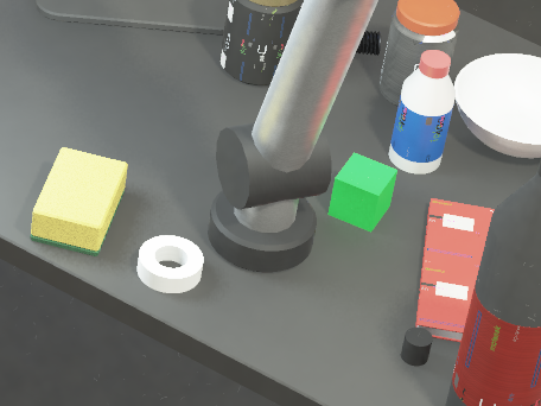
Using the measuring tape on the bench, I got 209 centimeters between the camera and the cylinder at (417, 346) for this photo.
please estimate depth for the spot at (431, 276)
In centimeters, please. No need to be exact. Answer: 217 centimeters
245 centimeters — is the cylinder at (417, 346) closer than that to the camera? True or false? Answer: true
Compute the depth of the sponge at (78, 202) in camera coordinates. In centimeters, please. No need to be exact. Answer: 215 centimeters
